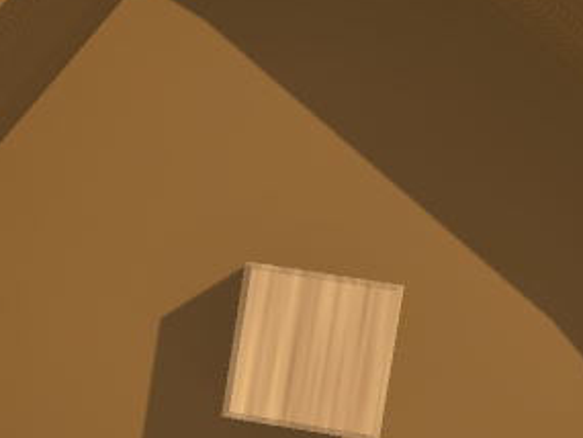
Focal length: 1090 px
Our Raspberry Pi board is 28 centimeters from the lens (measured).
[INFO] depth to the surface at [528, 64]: 23 centimeters
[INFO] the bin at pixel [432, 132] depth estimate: 23 centimeters
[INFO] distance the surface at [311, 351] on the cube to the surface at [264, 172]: 5 centimeters
